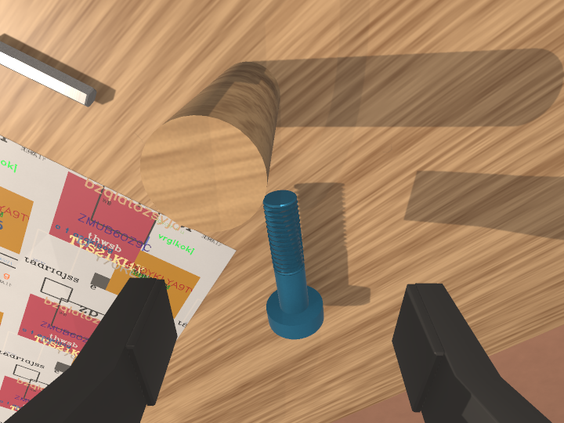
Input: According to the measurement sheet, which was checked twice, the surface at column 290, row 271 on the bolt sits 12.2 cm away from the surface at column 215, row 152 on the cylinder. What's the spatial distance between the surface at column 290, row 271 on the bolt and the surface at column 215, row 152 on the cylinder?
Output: 12.2 cm.
